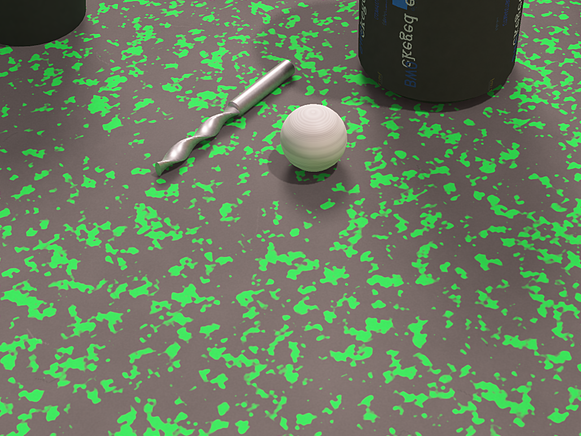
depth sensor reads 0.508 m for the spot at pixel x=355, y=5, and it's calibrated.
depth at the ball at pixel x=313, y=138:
0.412 m
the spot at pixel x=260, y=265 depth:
0.397 m
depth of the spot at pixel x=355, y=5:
0.508 m
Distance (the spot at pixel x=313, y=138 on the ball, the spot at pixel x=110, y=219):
0.081 m
